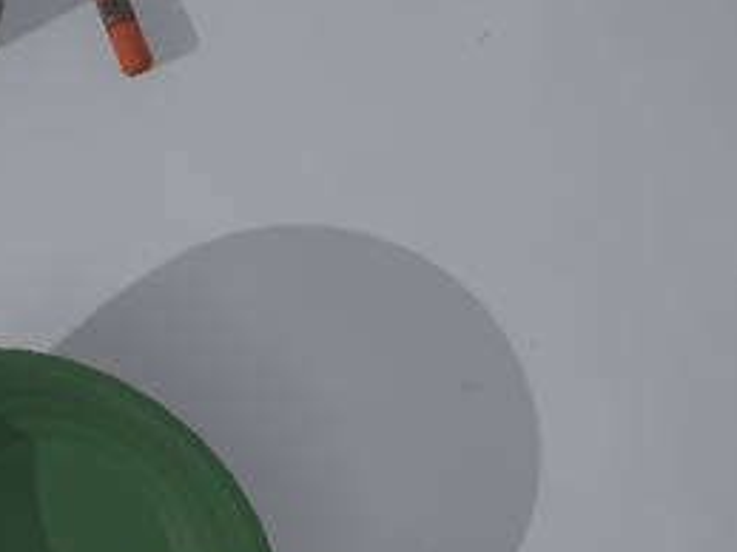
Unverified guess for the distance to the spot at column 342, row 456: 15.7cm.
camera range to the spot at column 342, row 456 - 20.4cm
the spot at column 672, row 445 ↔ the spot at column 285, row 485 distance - 10.9cm
